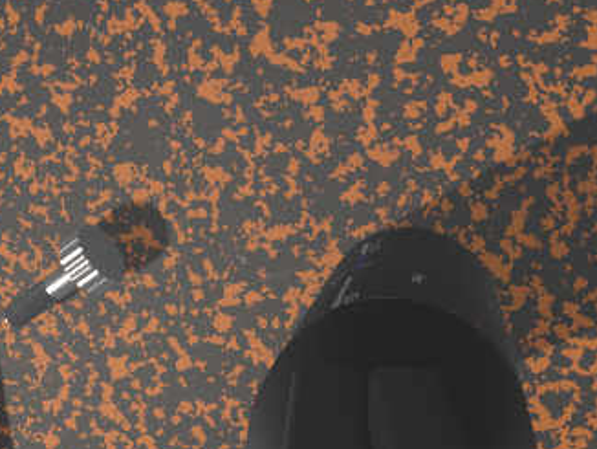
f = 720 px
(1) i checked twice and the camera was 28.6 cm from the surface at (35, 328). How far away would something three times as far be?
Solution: That comes to 85.8 cm.
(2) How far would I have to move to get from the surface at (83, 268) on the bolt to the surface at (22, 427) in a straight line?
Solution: 8.6 cm
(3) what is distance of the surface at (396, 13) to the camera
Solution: The camera is 23.9 cm from the surface at (396, 13).
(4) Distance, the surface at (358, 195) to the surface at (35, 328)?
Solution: I get 13.7 cm.
